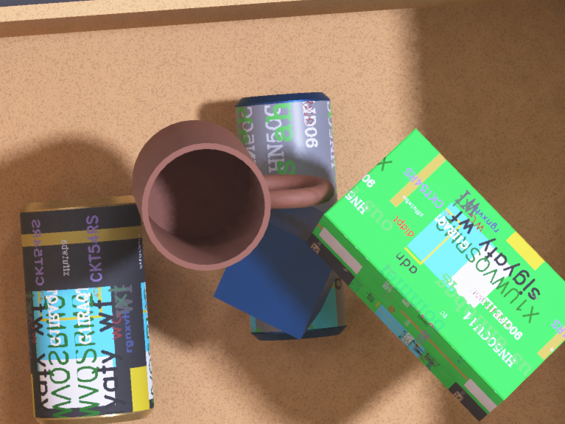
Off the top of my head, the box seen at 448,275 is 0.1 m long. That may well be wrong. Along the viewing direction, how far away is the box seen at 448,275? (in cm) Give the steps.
Real span ~ 13.0 cm
Edges: (358, 183), (537, 367)
Span in the image = sqrt((537 - 358)**2 + (367 - 183)**2) = 257 px
Focal length ~ 3250 px
Distance = focal length * real span / span in the image = 3250 * 13.0 / 257 = 164.4 cm
